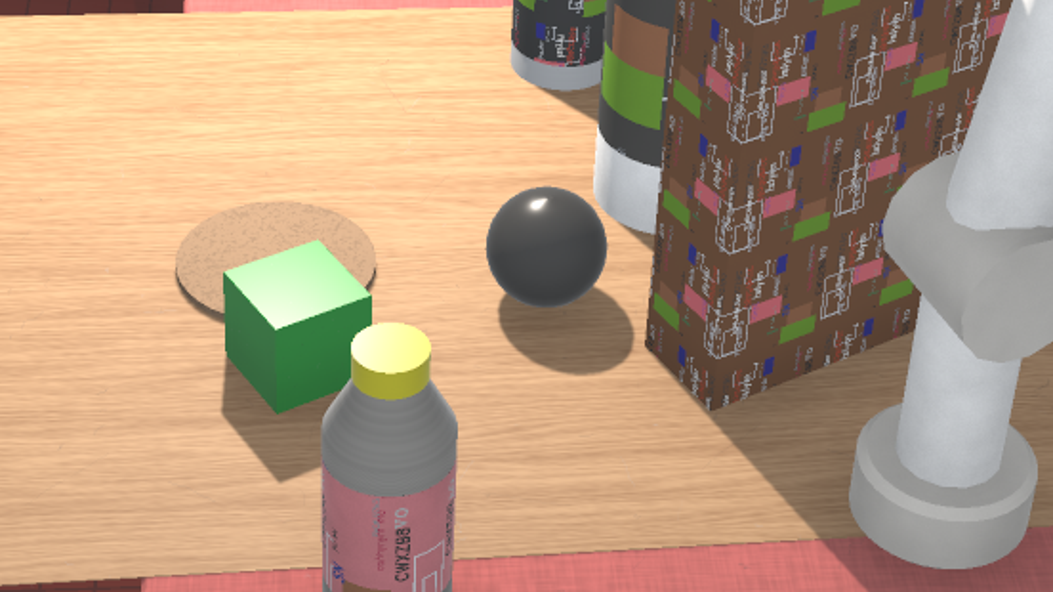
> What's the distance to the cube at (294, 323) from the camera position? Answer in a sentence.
The camera is separated from the cube at (294, 323) by 42.2 inches.
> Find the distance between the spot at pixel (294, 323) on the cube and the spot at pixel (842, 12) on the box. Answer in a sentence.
The spot at pixel (294, 323) on the cube and the spot at pixel (842, 12) on the box are 10.7 inches apart.
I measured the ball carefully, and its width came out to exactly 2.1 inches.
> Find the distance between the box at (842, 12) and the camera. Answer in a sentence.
The box at (842, 12) sits 39.6 inches from the camera.
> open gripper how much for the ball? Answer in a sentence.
The ball has a width of 2.1 inches.
